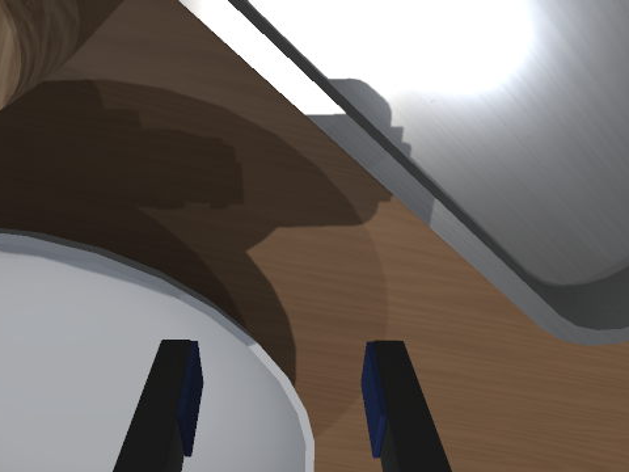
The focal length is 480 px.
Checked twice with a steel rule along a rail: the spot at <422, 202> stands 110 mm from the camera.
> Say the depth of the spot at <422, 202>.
From what you told me, 110 mm.
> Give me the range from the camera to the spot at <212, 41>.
106 mm.
